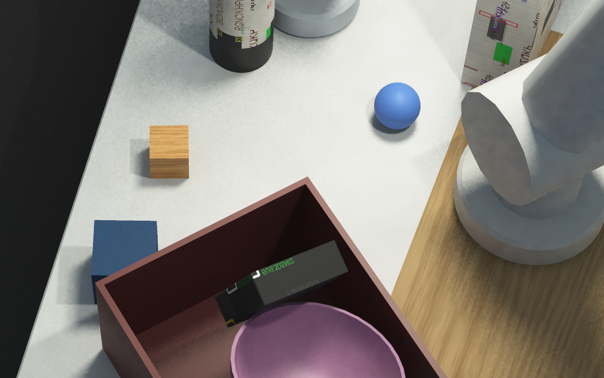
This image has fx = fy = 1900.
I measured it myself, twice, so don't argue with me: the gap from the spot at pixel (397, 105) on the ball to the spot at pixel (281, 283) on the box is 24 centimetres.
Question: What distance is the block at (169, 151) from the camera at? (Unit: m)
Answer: That's 1.37 meters.

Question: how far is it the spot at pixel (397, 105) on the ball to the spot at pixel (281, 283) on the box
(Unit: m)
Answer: It comes to 0.24 meters.

